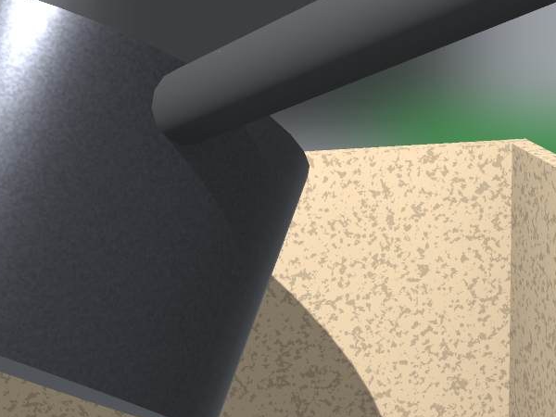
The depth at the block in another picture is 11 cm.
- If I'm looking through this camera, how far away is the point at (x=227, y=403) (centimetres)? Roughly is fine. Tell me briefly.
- 53 cm.
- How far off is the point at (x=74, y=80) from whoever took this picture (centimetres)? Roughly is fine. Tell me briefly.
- Approximately 33 cm.
